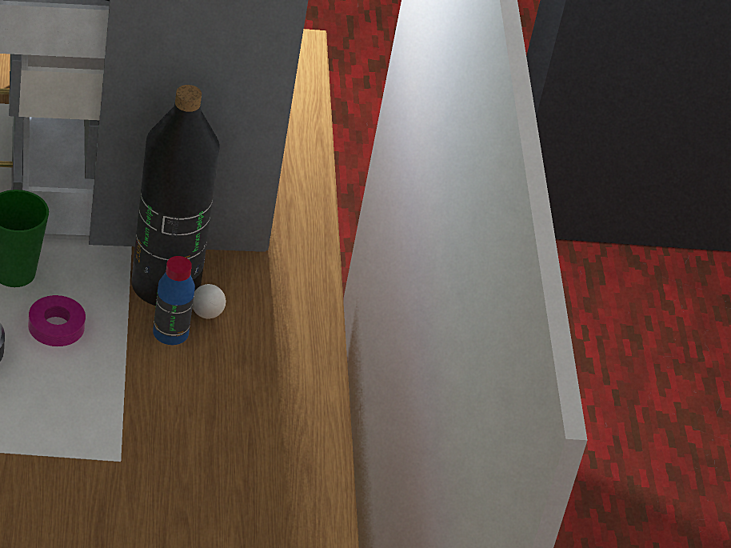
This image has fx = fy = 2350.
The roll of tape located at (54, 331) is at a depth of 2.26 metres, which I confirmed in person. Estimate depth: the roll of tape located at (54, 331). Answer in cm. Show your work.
Depth ~ 226.0 cm (as stated)
Answer: 226.0 cm
